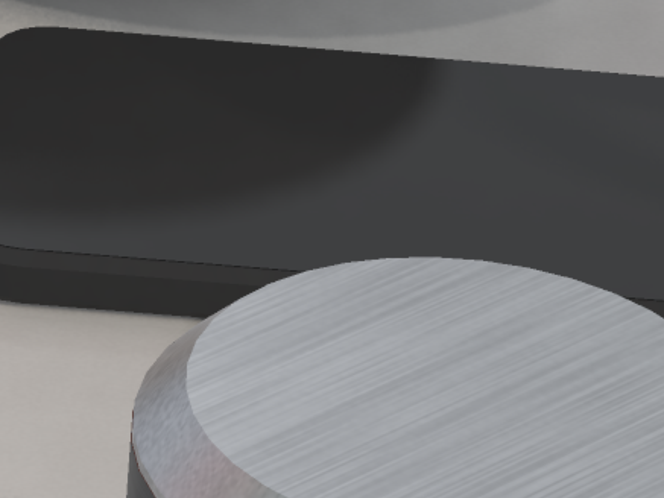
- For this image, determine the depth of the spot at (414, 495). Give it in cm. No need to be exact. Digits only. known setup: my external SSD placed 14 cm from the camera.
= 39
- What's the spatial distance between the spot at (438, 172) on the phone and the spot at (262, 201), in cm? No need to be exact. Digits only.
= 3
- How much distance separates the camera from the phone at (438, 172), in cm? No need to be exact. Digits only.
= 70
